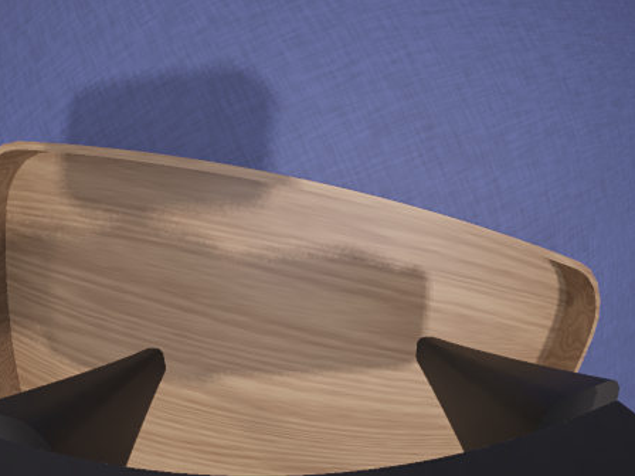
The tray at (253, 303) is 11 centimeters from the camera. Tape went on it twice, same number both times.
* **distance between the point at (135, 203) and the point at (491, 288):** 13 centimeters.
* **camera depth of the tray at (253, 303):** 11 centimeters.
